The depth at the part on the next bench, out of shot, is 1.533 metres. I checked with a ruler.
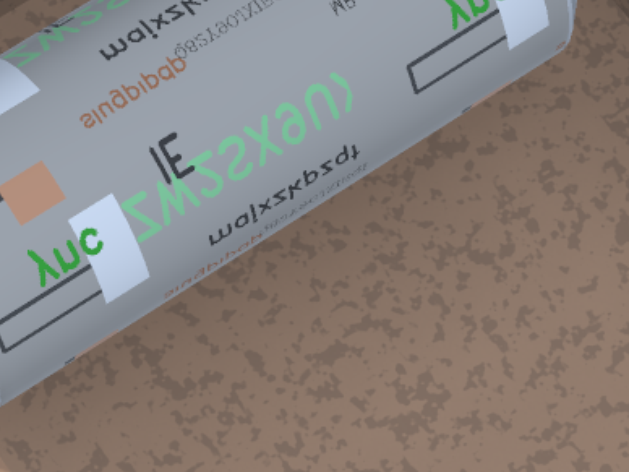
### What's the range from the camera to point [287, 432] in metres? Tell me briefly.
Roughly 0.55 metres.

